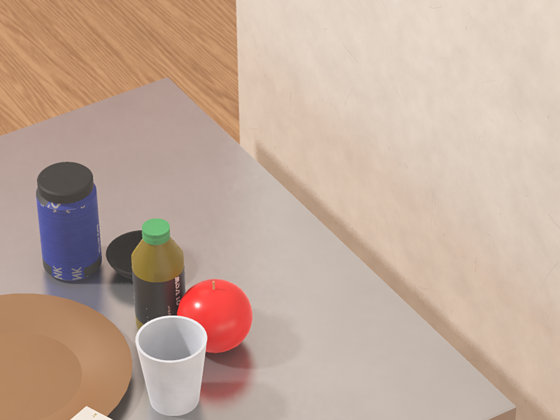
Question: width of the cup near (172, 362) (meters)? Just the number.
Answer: 0.06

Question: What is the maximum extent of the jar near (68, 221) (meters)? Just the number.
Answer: 0.14

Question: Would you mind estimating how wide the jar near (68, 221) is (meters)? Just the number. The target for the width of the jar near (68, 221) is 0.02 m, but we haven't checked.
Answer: 0.07

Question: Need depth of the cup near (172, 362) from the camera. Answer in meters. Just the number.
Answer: 2.2

